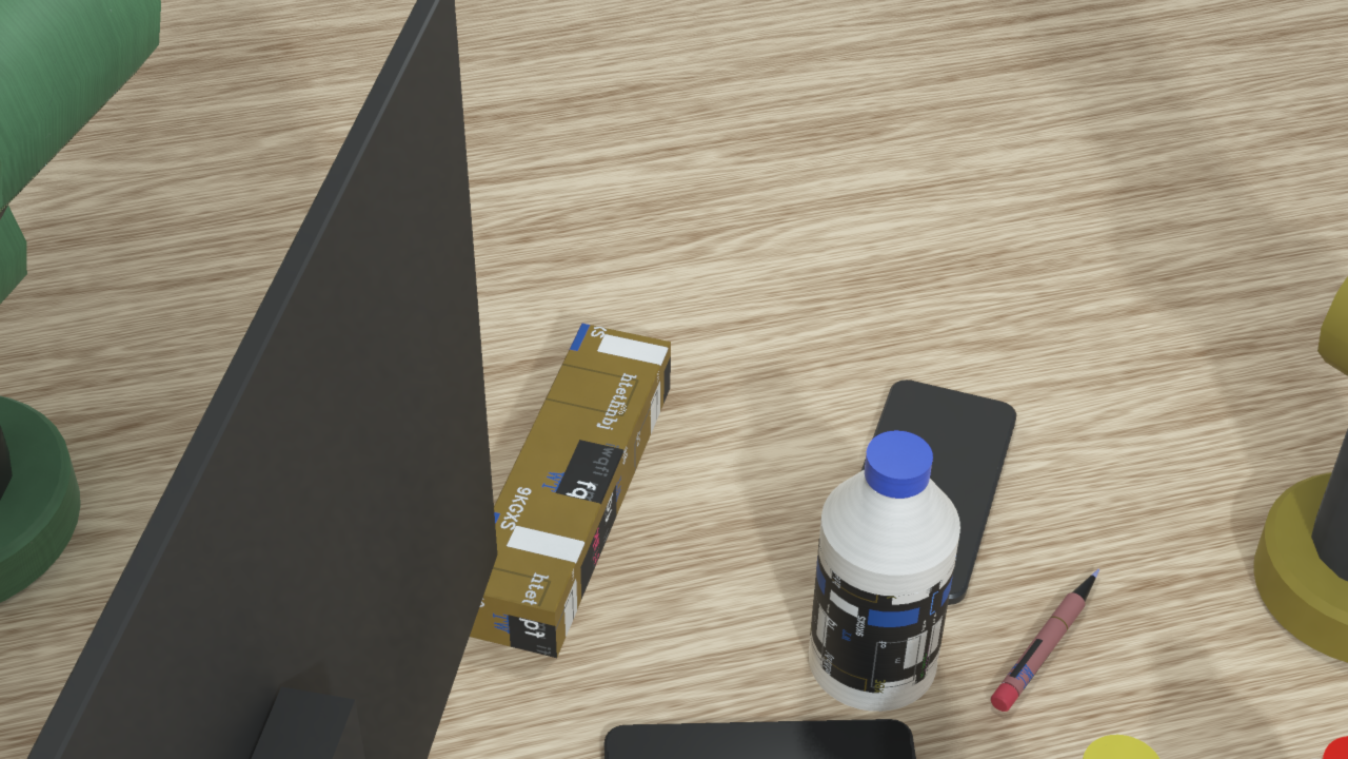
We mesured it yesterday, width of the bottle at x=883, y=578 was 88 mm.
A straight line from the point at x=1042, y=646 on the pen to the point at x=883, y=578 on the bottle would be 183 mm long.
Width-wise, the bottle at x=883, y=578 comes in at 88 mm.
